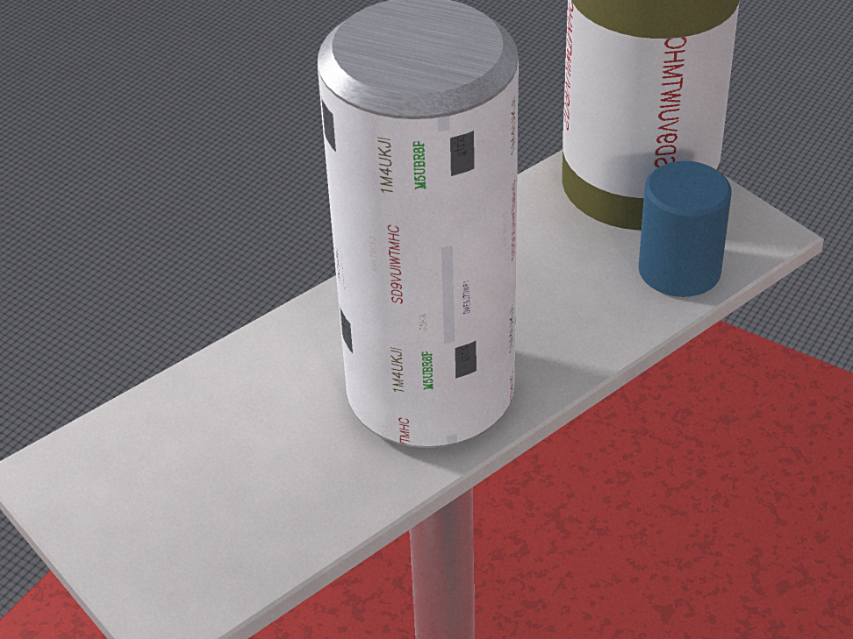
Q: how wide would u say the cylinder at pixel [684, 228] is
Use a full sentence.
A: The width of the cylinder at pixel [684, 228] is 2.8 cm.
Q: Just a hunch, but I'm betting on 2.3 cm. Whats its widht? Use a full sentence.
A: Edge to edge, the cylinder at pixel [684, 228] spans 2.8 cm.
